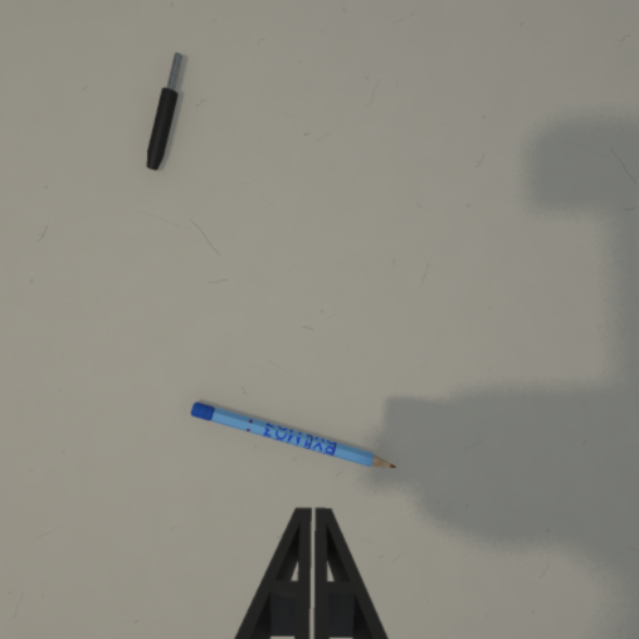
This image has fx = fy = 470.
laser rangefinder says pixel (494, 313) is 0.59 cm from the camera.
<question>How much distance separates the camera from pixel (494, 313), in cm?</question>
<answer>It looks closer to 24.4 cm, so I'd double-check that 0.59 cm.</answer>
